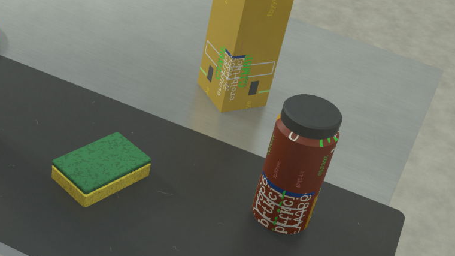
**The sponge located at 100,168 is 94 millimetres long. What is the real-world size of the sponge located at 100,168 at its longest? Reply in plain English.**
94 millimetres.

